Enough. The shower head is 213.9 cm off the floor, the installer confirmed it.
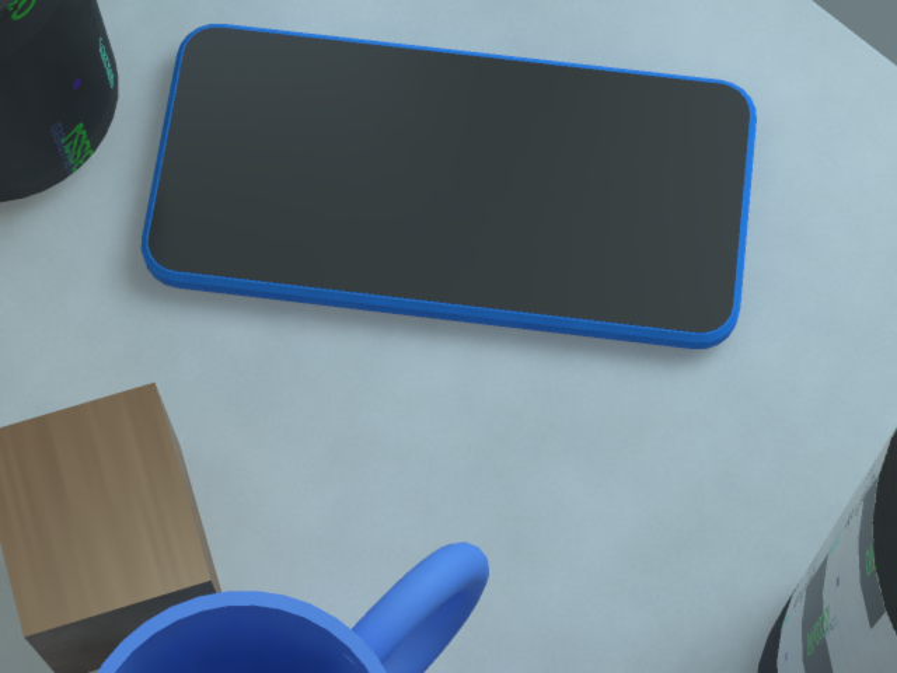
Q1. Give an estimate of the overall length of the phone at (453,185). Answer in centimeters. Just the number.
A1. 15.1

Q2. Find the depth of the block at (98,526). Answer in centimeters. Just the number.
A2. 47.8

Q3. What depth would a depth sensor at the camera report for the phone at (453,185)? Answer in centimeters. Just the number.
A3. 55

